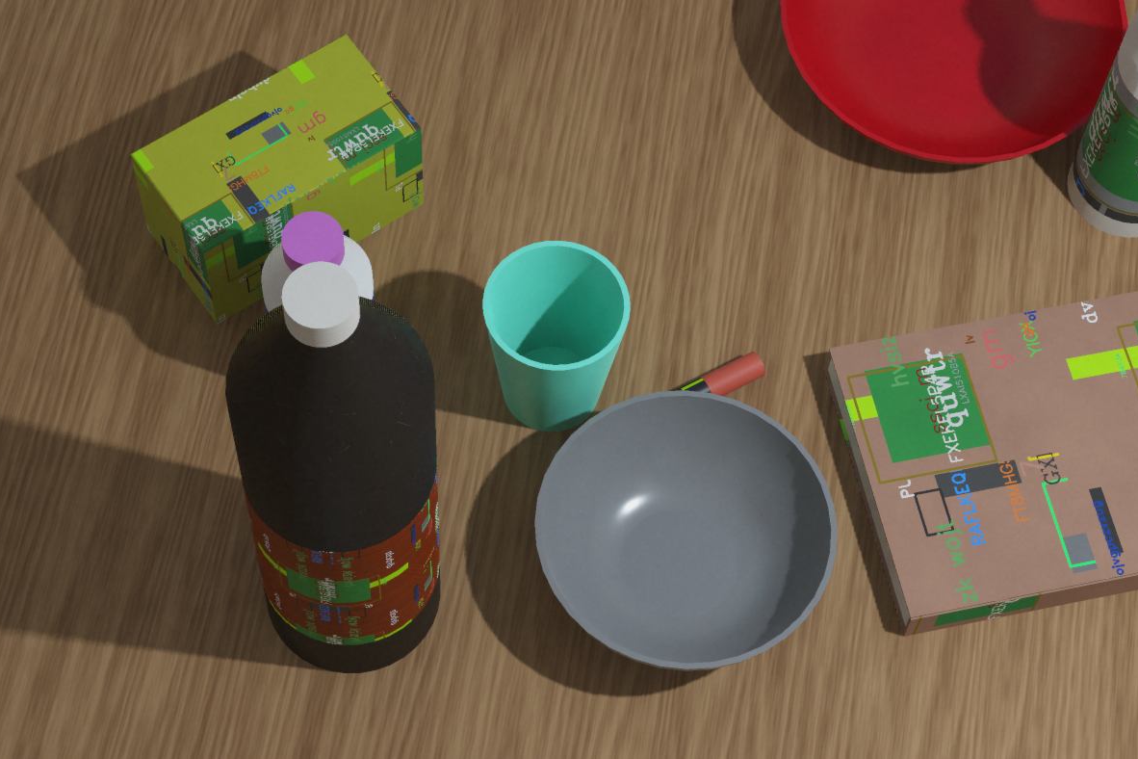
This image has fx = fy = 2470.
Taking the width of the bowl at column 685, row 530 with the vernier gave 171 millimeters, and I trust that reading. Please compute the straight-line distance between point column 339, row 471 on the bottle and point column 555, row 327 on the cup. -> 347 millimeters.
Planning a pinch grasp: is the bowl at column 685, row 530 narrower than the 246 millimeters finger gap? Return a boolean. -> True
